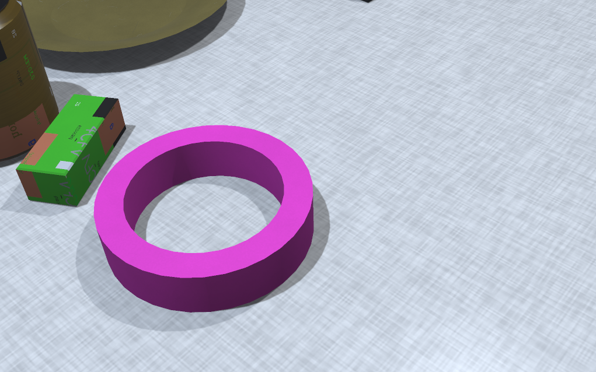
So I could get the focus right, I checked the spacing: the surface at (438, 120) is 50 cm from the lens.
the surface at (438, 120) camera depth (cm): 50
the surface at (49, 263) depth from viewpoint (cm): 40.8
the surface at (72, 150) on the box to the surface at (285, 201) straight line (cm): 15.4
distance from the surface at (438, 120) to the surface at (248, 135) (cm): 15
